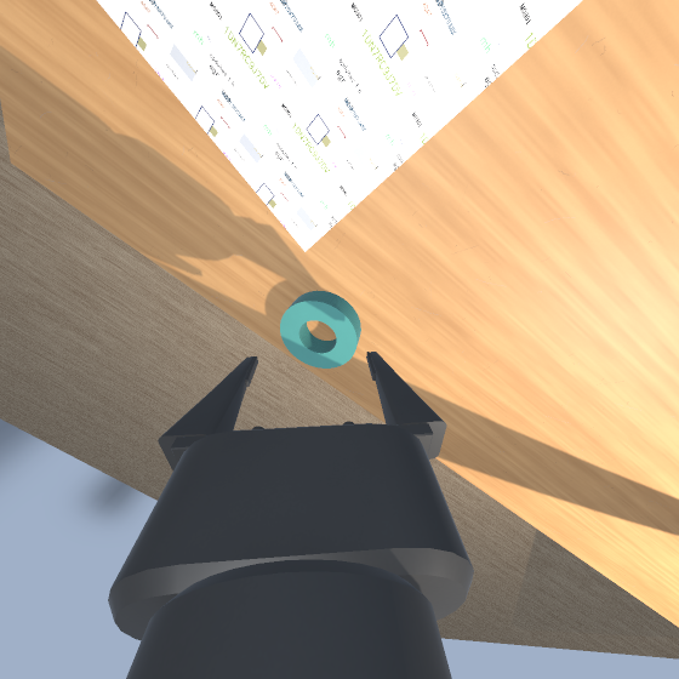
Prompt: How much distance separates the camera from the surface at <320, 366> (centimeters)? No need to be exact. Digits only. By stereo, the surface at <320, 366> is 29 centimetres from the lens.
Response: 29

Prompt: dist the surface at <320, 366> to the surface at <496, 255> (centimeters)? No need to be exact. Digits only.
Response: 19

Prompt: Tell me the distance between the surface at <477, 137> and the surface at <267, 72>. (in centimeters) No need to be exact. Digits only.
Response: 15

